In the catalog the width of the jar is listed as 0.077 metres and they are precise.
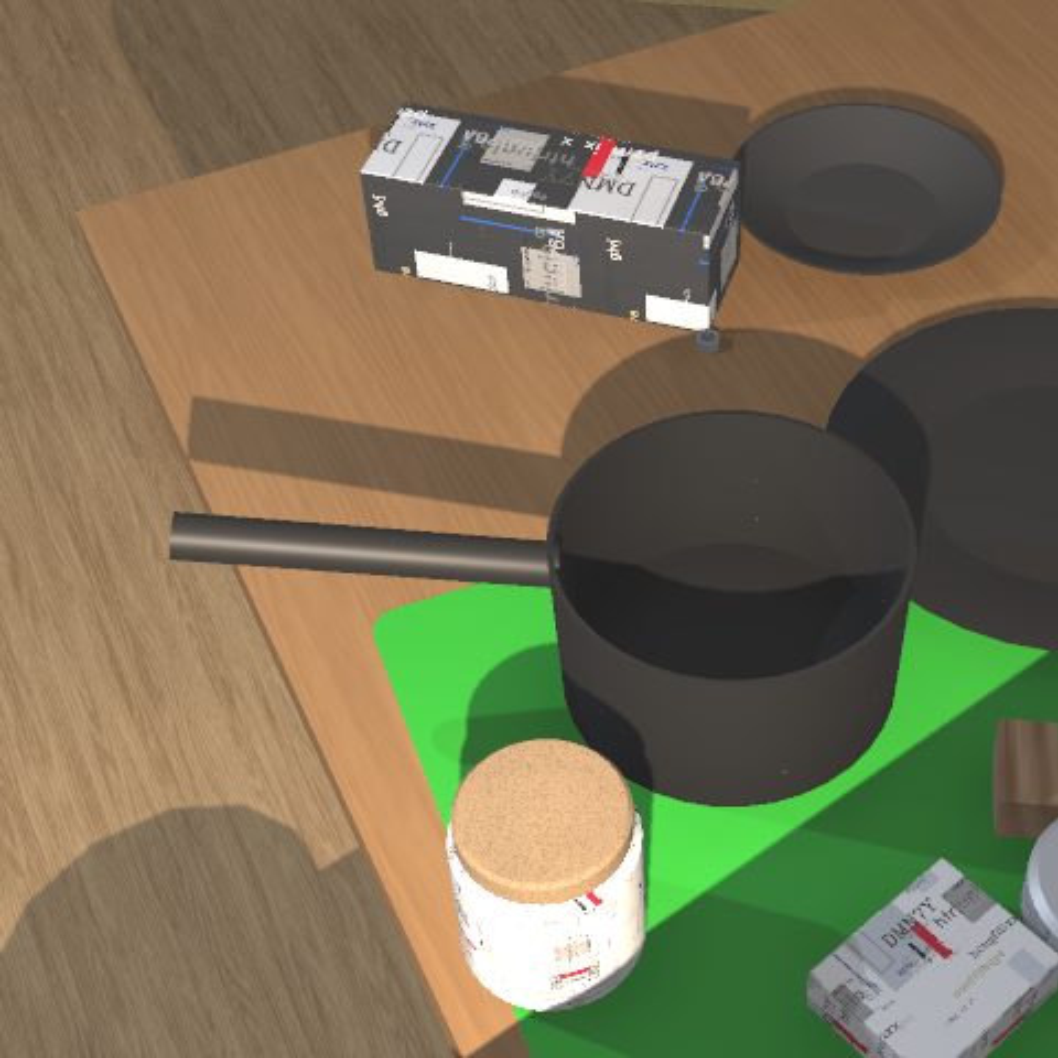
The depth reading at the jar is 0.803 metres.
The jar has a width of 0.077 metres.
